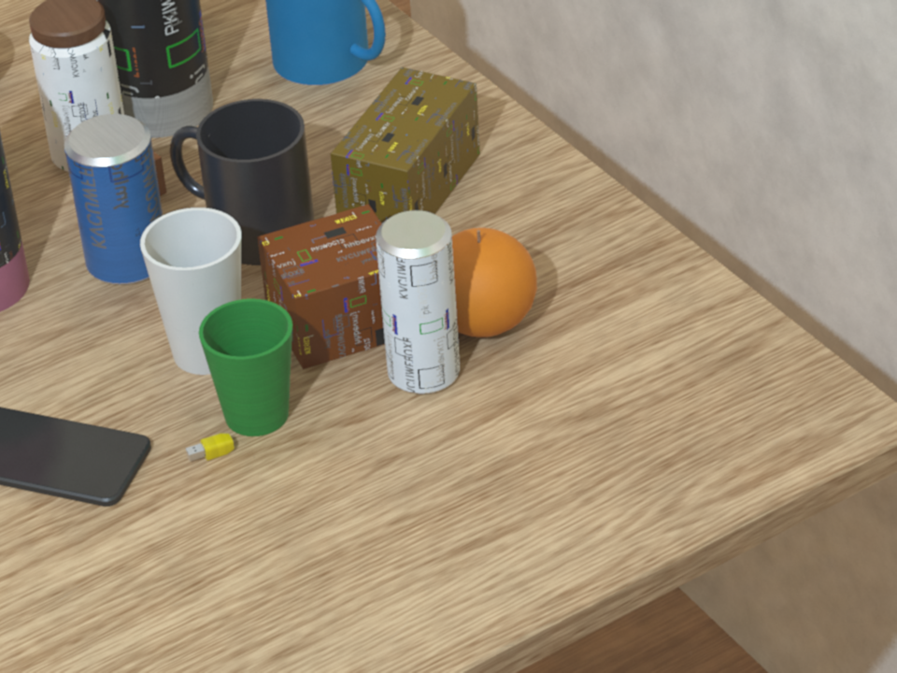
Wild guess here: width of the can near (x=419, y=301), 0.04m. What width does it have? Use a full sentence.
The can near (x=419, y=301) has a width of 0.05m.
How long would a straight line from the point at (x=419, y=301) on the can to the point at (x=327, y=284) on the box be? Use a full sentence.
The Euclidean distance from the point at (x=419, y=301) on the can to the point at (x=327, y=284) on the box measures 0.09m.
